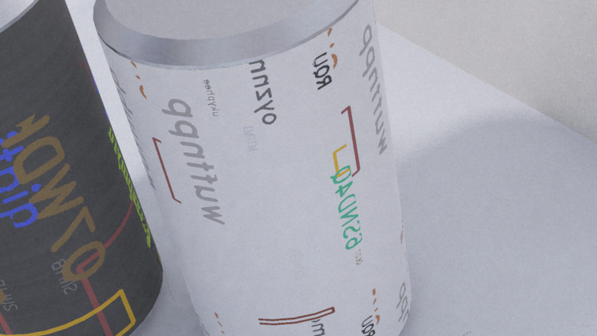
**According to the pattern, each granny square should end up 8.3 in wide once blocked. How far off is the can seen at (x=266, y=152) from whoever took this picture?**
It's about 8.9 in away.

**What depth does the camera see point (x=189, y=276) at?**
About 10.6 in from the camera.

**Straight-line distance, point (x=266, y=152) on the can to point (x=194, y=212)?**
That's roughly 1.2 in.

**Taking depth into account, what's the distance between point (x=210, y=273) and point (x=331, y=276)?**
Estimated: 1.3 in.

